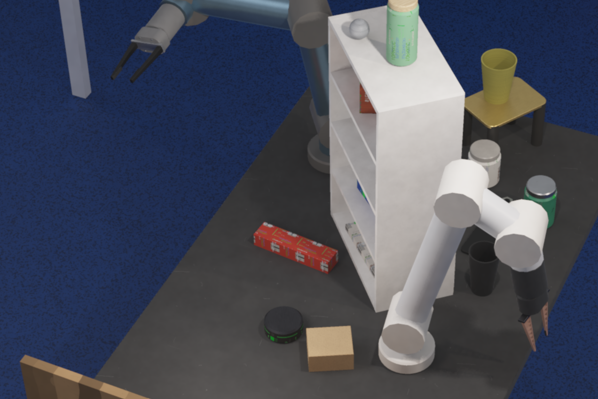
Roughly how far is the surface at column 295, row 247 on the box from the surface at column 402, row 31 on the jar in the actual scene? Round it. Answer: 0.7 m
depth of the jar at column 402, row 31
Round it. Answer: 3.3 m
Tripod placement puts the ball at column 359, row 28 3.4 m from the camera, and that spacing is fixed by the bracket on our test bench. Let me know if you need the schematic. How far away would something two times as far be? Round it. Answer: 6.8 m
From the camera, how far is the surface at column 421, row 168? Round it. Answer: 3.4 m
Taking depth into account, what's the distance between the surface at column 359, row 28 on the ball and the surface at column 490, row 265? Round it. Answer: 0.6 m
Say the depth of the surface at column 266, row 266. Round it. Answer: 3.7 m
